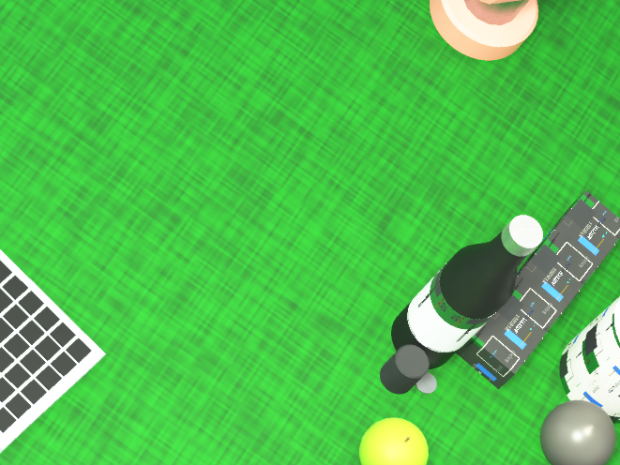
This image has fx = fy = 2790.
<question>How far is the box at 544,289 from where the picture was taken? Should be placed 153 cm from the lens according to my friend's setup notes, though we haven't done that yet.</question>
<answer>252 cm</answer>
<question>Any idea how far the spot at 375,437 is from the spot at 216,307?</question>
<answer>18 cm</answer>
